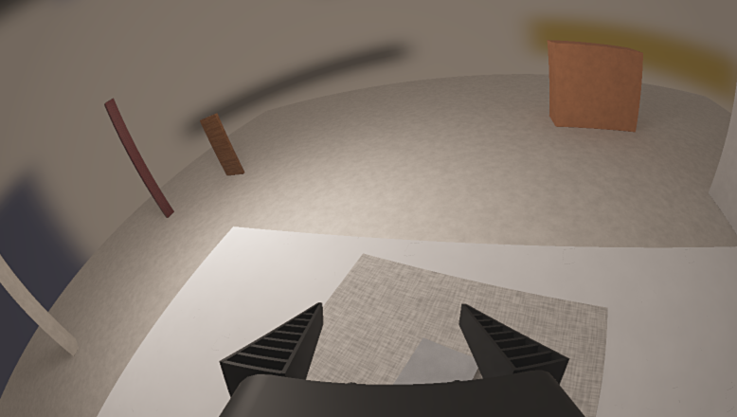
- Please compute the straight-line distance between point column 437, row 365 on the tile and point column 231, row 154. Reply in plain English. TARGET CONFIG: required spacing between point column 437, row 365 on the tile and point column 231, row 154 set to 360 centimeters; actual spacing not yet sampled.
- Between point column 437, row 365 on the tile and point column 231, row 154, the distance is 285.1 centimeters.
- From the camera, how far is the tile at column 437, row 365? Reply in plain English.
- The depth of the tile at column 437, row 365 is 26.4 centimeters.
